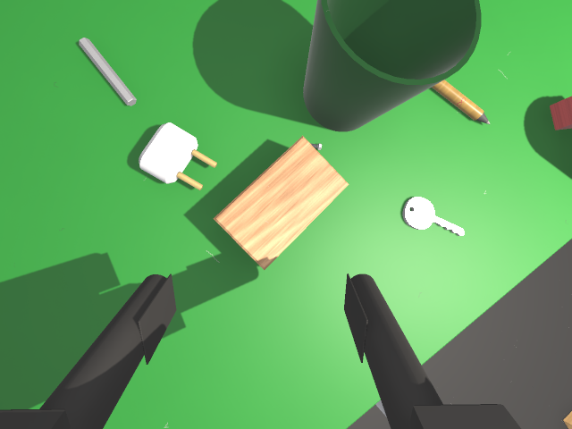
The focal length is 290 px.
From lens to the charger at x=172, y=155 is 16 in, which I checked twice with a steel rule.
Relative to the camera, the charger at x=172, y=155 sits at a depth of 16 in.
